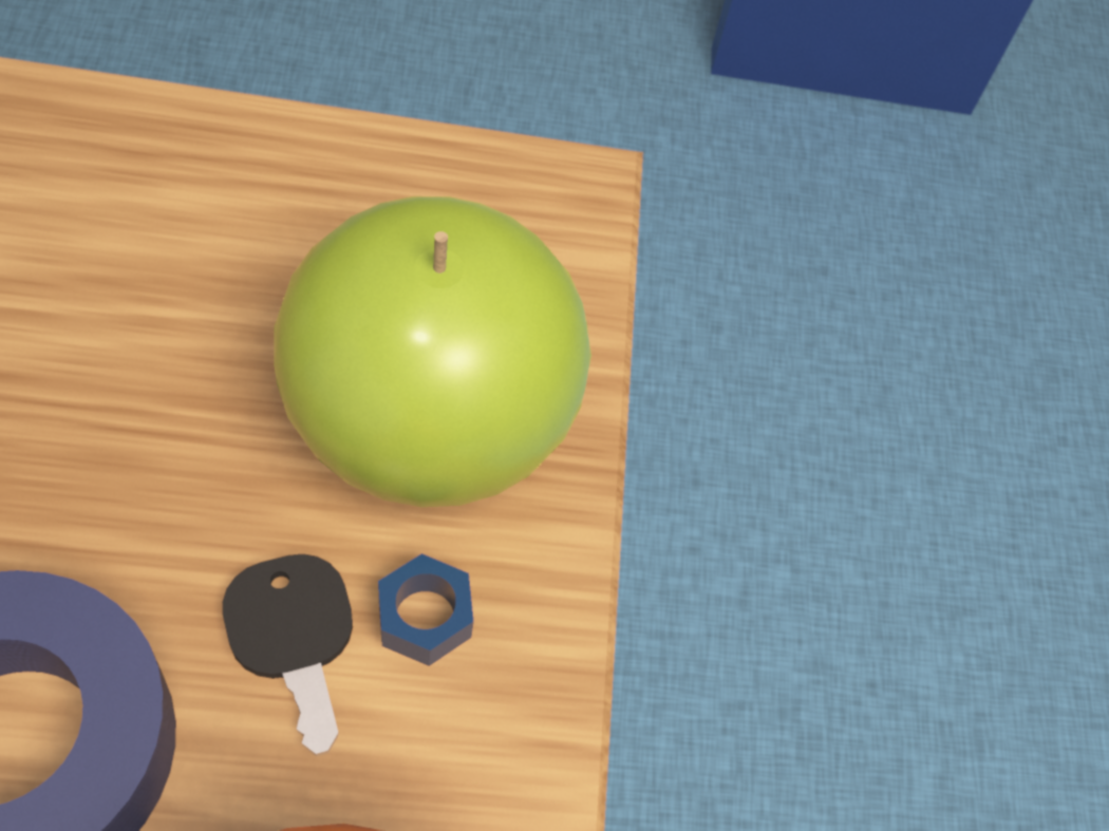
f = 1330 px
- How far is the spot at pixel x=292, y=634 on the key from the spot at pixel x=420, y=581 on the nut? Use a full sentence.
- A string stretched from the spot at pixel x=292, y=634 on the key to the spot at pixel x=420, y=581 on the nut would measure 2.9 cm.
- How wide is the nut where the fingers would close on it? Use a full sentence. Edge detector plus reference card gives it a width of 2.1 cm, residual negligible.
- In reality, the nut is 2.1 cm wide.
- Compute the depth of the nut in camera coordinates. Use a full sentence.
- The depth of the nut is 31.7 cm.
